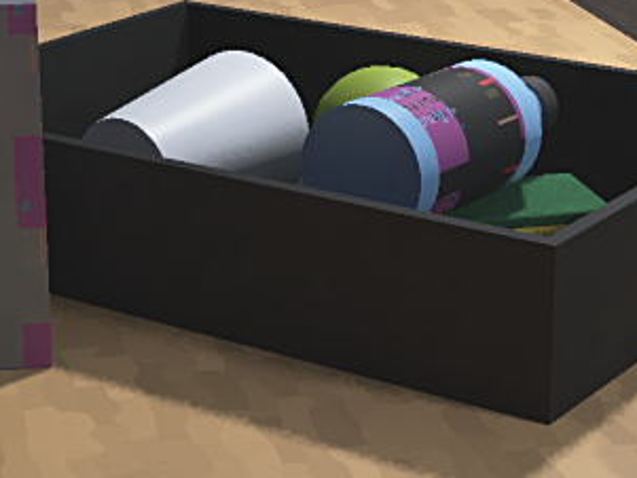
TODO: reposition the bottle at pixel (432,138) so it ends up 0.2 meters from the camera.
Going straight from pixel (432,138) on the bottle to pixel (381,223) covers 0.07 meters.
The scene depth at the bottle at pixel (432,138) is 0.9 meters.
